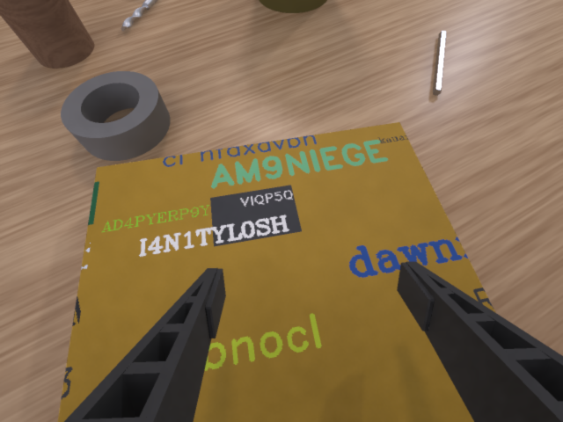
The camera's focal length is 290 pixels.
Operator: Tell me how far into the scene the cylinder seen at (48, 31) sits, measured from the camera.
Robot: 18.7 cm
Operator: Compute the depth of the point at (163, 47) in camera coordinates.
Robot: 21.7 cm
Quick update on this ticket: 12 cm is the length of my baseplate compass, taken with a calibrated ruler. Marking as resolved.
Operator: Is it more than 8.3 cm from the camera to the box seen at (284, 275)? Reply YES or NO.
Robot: YES
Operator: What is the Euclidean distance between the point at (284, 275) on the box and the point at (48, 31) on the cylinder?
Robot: 22.1 cm
